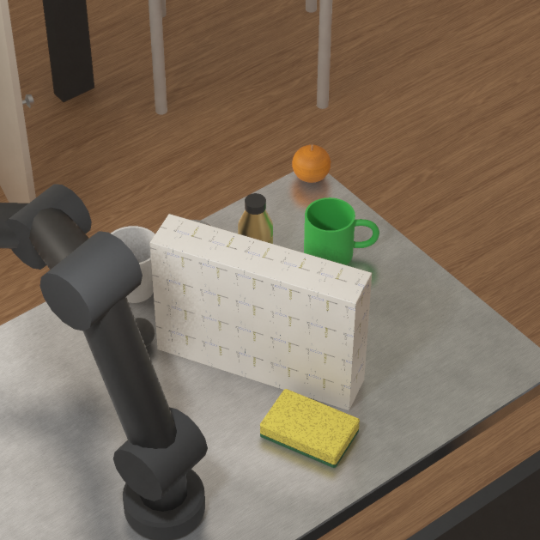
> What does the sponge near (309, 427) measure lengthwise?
~0.12 m
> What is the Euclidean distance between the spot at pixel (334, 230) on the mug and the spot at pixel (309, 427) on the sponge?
~0.33 m
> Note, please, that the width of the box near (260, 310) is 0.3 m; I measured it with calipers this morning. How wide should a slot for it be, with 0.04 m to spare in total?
0.34 m
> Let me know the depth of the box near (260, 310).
~2.07 m
